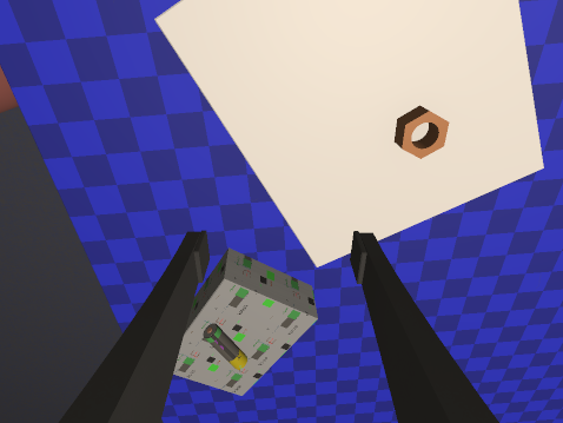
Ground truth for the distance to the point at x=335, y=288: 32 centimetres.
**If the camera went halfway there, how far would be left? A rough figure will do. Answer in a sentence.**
That comes to 16 centimetres.

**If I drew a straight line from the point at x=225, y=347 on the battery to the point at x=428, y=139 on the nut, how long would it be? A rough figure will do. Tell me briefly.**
22 centimetres

